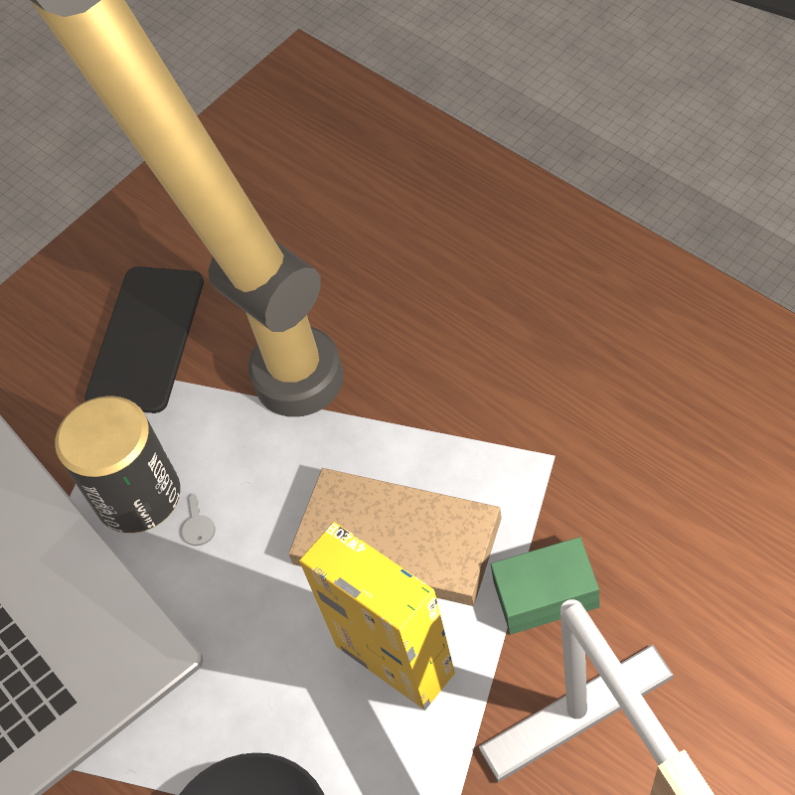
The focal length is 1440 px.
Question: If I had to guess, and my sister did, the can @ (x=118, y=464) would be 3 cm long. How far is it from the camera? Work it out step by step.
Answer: True size: about 12.3 cm
Endpoints: (80, 405), (160, 523)
Size in pixels = sqrt((160 - 80)^2 + (523 - 405)^2) = 143 px
Depth = focal length * true size / size in pixels = 1440 * 12.3 / 143 = 123.9 cm
